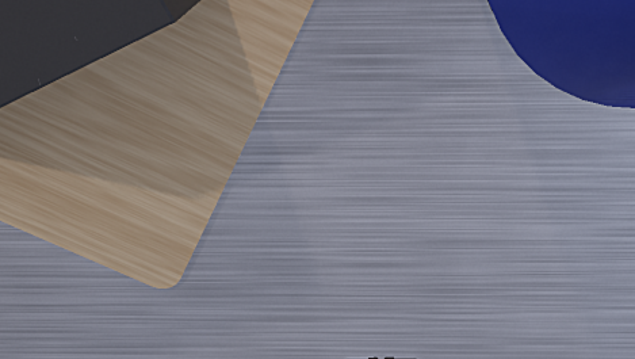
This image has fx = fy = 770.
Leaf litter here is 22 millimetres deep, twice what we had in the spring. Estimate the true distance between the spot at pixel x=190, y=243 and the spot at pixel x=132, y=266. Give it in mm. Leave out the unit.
29
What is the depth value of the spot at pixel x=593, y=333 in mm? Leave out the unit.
330
